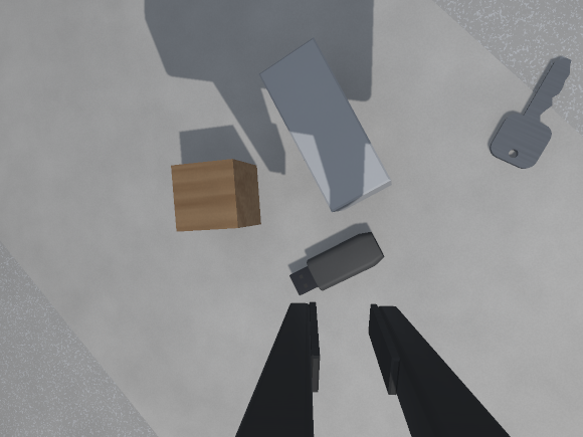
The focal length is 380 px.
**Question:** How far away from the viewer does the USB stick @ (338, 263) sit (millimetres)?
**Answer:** 191

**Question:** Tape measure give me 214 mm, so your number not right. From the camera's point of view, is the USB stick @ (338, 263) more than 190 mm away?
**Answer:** Yep

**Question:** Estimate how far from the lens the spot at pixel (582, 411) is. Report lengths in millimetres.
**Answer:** 194

